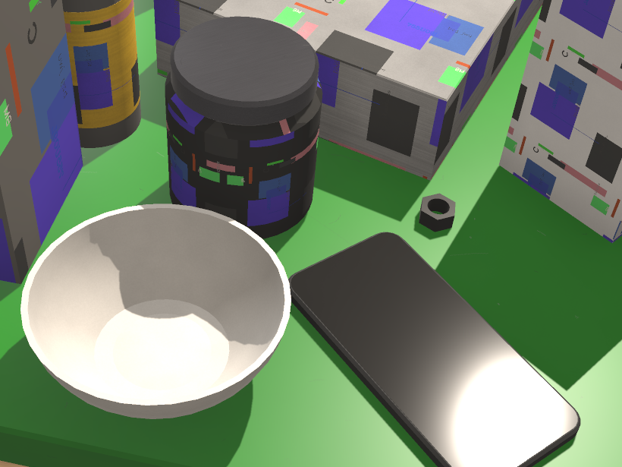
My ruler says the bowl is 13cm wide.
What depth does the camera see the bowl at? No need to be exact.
That's 57cm.
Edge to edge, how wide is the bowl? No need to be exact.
According to the information above, 13cm.
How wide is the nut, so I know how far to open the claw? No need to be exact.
2cm wide.
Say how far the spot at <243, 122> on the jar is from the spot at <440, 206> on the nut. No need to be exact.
16cm
